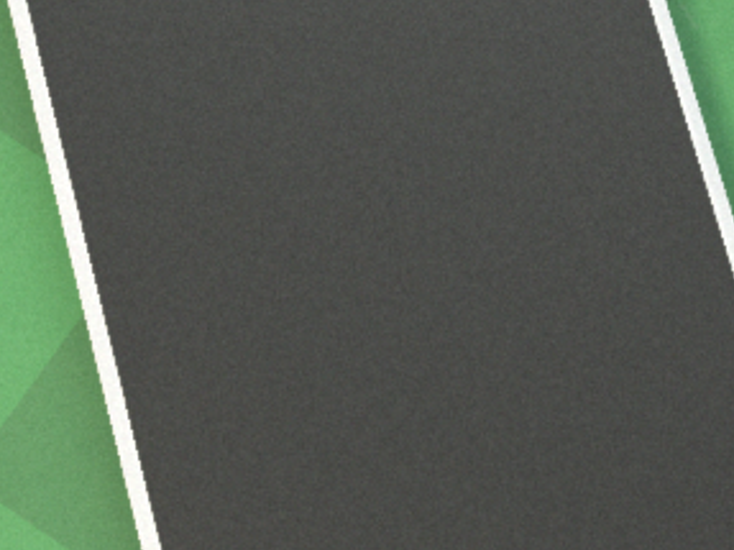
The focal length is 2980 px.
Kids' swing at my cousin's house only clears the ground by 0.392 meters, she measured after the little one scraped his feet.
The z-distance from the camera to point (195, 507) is 0.324 meters.
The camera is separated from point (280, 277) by 0.33 meters.
